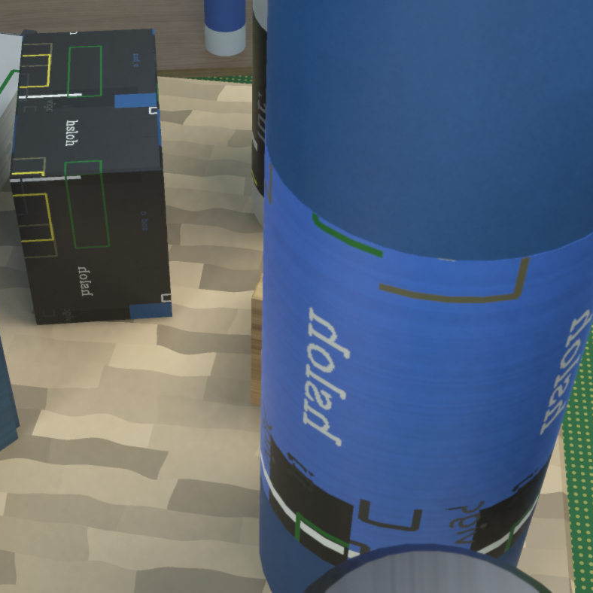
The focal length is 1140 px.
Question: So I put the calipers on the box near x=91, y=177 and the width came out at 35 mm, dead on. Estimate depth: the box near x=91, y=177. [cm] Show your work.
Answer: Actual span ≈ 3.5 cm (given)
Edges: (10, 180), (162, 171)
Span in the image = √((162 - 10)² + (180 - 171)²) = 152 px
Distance from the camera = focal length × actual span / span in the image = 1140 × 3.5 / 152 = 26.2 cm
